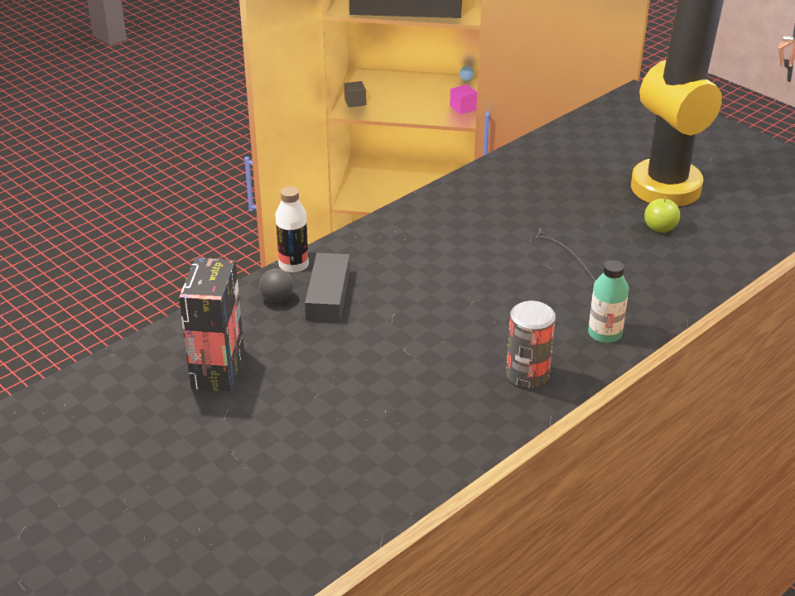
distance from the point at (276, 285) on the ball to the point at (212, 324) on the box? 0.23 m or so.
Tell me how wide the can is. About 0.06 m across.
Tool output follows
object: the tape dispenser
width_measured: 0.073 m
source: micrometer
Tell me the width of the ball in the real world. The ball: about 0.05 m.
